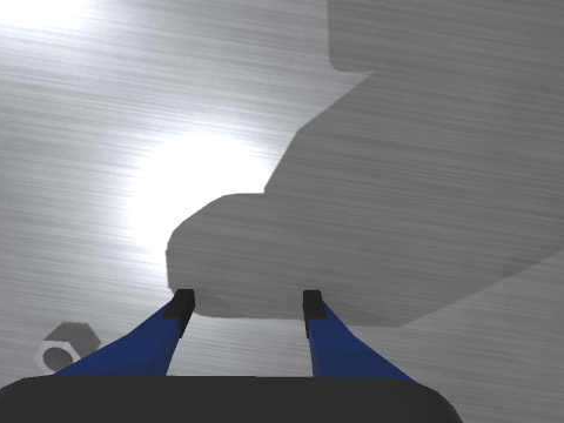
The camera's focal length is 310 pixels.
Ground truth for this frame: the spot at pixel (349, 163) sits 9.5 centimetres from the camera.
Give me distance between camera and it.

9.5 centimetres

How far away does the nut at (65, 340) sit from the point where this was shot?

about 10.3 centimetres

